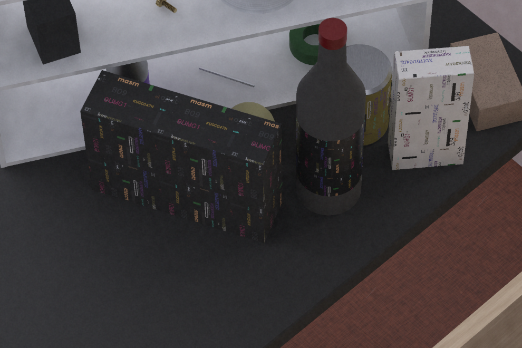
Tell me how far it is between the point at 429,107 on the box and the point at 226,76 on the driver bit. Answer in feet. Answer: 0.9 ft.
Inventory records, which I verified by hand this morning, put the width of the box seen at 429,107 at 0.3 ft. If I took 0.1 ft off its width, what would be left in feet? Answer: 0.2 ft.
